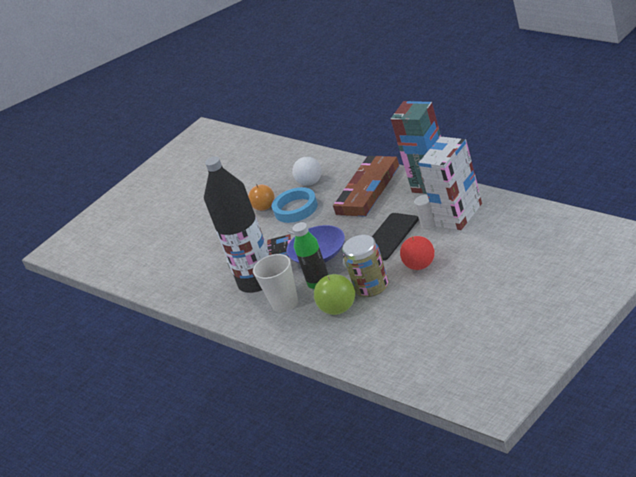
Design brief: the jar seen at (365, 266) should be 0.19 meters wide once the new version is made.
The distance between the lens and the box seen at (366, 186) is 3.26 meters.
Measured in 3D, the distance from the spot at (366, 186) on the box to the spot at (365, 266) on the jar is 0.37 meters.
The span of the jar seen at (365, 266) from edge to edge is 0.07 meters.
